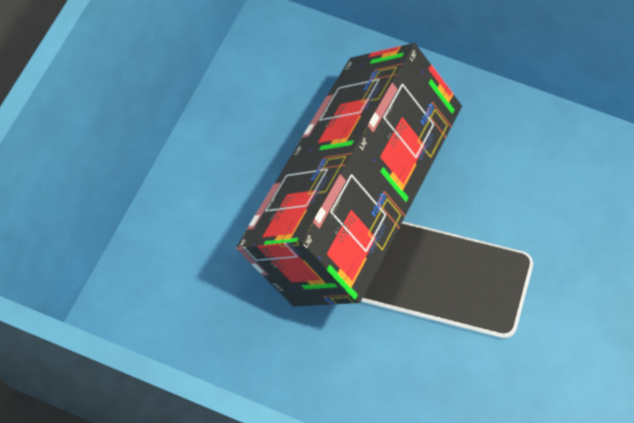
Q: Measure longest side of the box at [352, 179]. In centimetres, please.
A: approximately 20.8 cm
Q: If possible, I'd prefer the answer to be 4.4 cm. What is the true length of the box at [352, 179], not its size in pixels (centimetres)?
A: approximately 20.8 cm
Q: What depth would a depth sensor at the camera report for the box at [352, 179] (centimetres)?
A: approximately 87.5 cm
